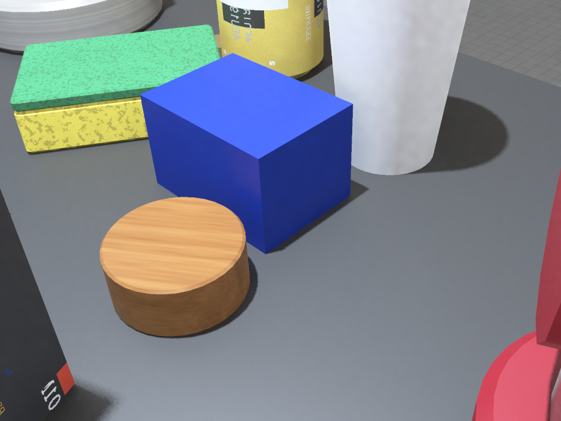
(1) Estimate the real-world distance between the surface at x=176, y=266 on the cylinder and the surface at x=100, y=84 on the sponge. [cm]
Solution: About 14 cm
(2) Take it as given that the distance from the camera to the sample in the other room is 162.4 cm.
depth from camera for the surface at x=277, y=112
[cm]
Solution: About 27.3 cm
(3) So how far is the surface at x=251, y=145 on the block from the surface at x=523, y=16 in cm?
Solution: About 209.5 cm
